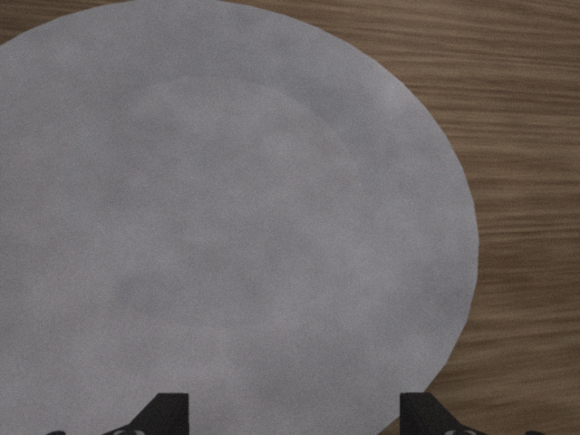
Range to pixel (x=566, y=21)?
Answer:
Somewhere near 357 millimetres.
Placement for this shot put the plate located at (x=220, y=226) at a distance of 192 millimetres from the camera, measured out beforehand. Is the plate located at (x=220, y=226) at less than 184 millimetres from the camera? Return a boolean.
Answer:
False
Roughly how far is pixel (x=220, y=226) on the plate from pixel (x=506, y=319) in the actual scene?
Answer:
Straight line: 151 millimetres.
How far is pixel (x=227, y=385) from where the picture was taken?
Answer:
The camera is 150 millimetres from pixel (x=227, y=385).
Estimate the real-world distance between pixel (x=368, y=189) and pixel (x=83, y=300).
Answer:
Straight line: 148 millimetres.
